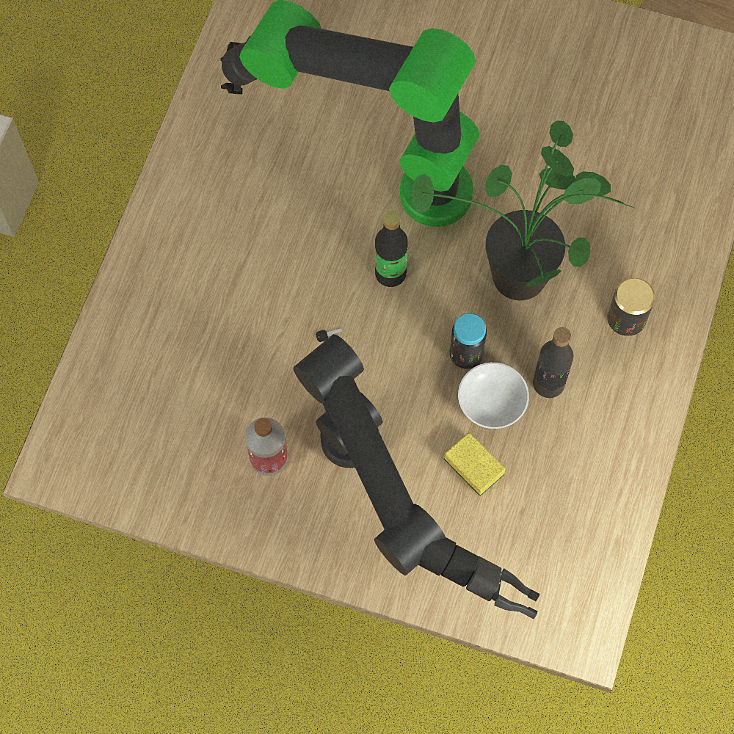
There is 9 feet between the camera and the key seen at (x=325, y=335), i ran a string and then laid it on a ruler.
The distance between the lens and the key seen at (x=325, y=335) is 9 feet.
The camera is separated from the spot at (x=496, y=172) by 8 feet.
